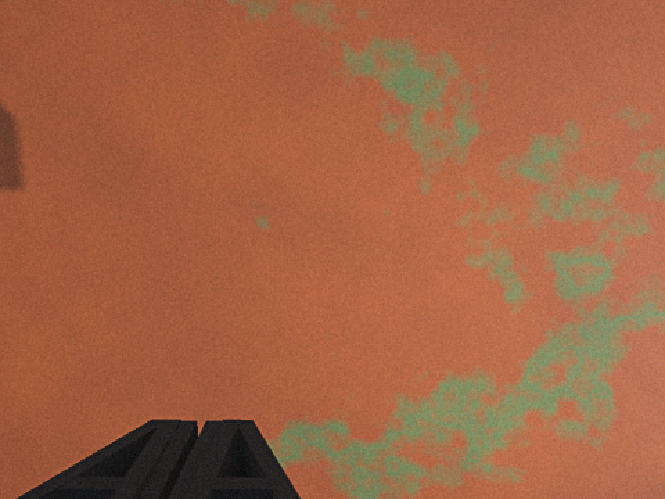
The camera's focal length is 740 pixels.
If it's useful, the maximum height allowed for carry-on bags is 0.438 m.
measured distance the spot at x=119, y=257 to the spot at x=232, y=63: 0.05 m
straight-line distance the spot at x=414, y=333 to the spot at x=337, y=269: 0.023 m
